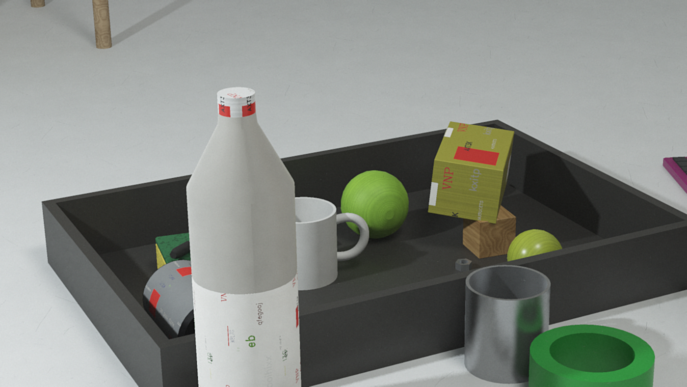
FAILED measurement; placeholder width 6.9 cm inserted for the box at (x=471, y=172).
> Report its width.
8.3 cm
